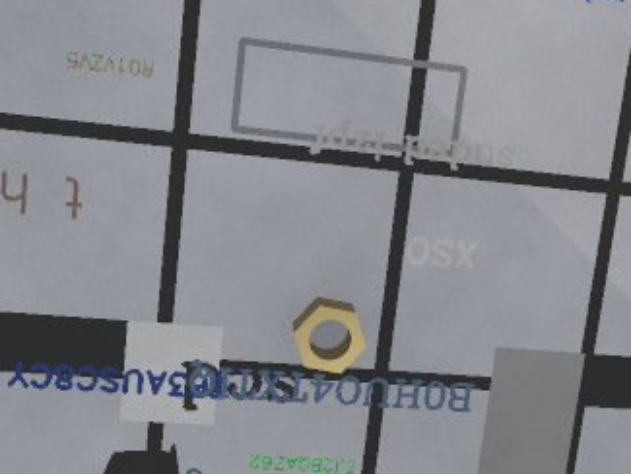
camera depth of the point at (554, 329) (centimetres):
20
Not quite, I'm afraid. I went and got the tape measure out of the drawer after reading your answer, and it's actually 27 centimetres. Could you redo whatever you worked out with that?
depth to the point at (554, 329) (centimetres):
27
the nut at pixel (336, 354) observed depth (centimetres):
26
